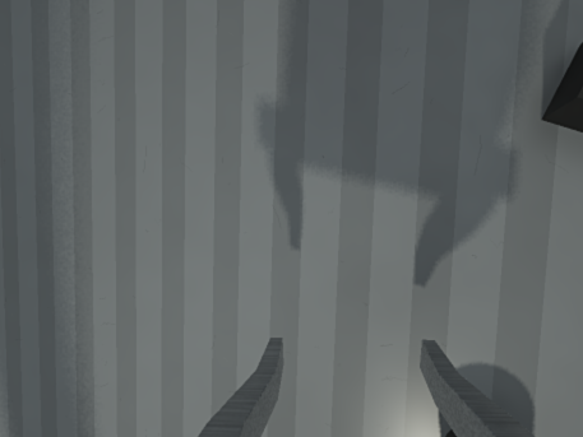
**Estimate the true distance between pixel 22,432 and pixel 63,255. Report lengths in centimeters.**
13.6 cm

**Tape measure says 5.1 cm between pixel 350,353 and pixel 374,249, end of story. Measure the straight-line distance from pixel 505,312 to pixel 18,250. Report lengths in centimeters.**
28.9 cm

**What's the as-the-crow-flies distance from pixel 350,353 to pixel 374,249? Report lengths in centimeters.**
5.1 cm

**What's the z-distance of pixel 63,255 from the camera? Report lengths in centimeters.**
21.4 cm

